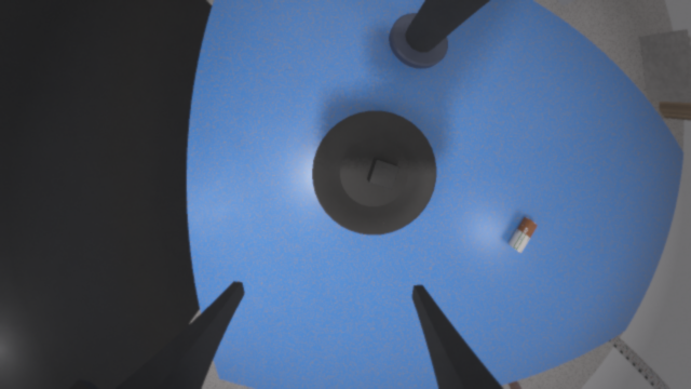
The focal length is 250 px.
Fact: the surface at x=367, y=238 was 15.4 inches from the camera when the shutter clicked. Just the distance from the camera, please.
15.4 inches
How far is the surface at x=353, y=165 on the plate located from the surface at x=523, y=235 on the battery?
13.1 inches
